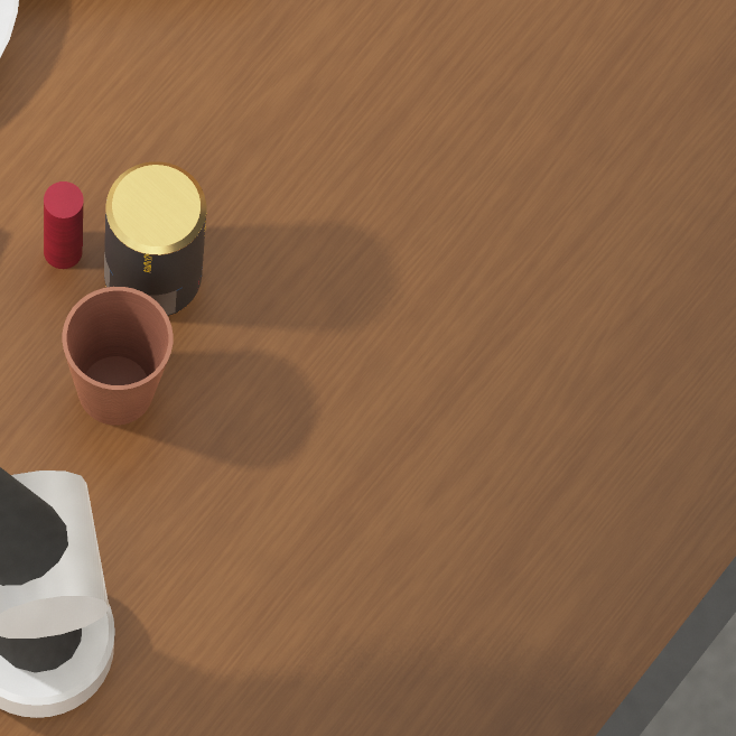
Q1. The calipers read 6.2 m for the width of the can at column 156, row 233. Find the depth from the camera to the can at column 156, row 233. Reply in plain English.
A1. Approximately 3.68 m.

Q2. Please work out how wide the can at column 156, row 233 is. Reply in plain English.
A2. I think there's been a mix-up: it looks like 0.06 m, not 6.2 m.

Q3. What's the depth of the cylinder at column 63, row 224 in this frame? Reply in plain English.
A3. It's 3.73 m away.

